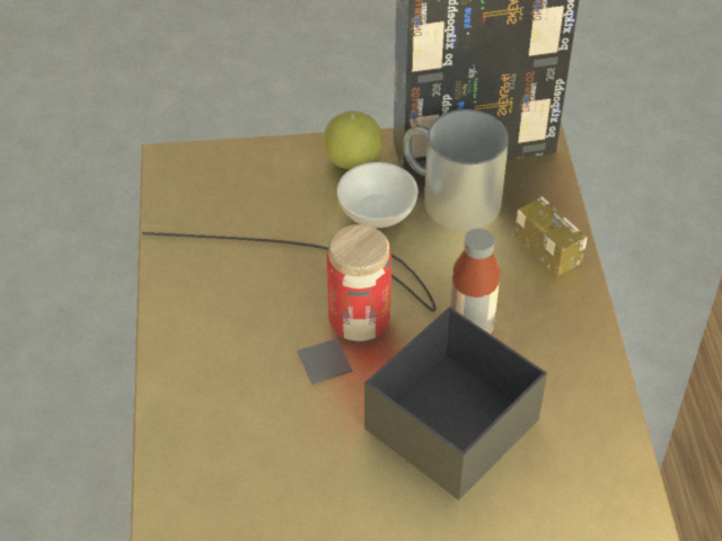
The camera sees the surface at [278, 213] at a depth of 1.53 m.
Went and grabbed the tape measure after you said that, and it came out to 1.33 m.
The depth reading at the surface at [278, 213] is 1.33 m.
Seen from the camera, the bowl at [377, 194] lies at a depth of 1.34 m.
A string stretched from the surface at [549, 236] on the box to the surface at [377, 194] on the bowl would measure 0.19 m.
